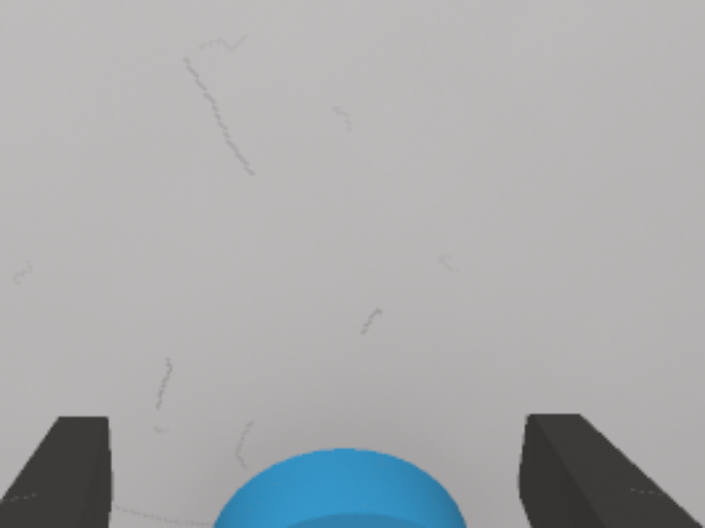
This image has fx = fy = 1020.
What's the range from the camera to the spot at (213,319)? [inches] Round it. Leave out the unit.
7

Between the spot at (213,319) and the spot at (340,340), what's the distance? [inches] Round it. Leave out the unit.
1

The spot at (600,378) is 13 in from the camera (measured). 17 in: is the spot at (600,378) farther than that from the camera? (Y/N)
N

